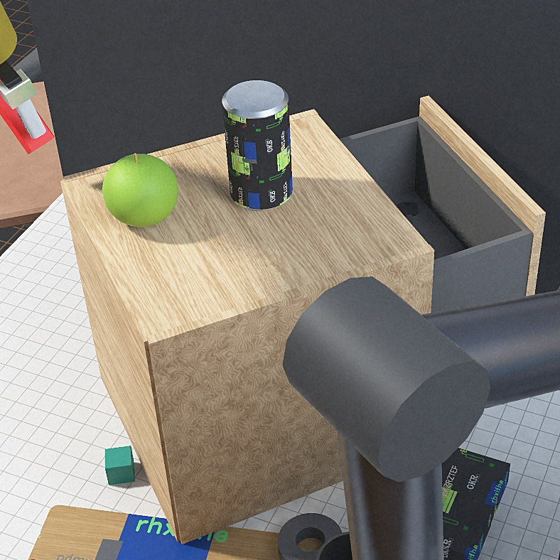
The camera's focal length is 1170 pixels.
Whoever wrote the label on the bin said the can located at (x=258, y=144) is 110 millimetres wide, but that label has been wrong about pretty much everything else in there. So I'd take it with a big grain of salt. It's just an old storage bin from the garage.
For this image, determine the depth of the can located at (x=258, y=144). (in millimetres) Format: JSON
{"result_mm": 1160}

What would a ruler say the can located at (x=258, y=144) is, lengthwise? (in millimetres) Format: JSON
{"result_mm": 134}

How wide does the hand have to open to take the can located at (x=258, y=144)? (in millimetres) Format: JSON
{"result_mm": 64}

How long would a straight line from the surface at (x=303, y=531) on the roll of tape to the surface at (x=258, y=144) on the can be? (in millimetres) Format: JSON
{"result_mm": 423}

